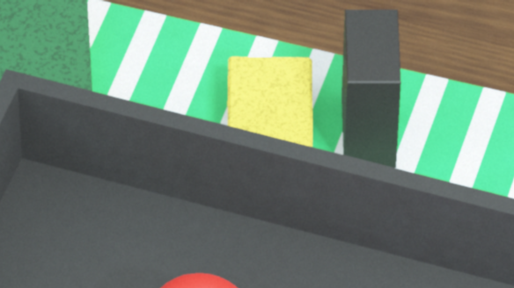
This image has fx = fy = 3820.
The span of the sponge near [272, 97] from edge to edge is 6 cm.
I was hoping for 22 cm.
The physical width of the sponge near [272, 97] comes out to 6 cm.
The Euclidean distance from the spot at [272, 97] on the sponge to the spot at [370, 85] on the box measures 10 cm.
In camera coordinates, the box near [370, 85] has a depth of 258 cm.
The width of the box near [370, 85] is 4 cm.
